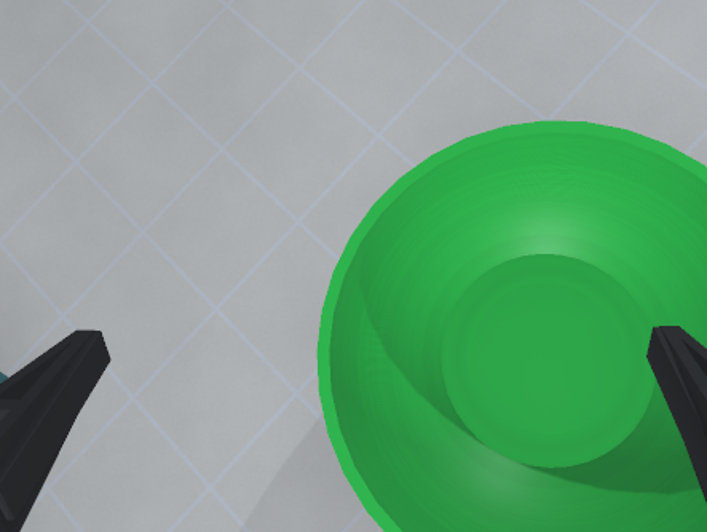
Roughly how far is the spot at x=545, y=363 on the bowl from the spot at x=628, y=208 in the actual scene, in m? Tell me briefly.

Straight-line distance, the spot at x=545, y=363 on the bowl to the spot at x=628, y=208: 0.048 m.

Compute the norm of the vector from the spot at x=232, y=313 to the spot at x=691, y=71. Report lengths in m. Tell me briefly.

As the crow flies, the spot at x=232, y=313 to the spot at x=691, y=71 is 0.158 m.

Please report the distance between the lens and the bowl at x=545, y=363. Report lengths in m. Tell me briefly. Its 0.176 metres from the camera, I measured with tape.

In camera coordinates, the bowl at x=545, y=363 has a depth of 0.176 m.

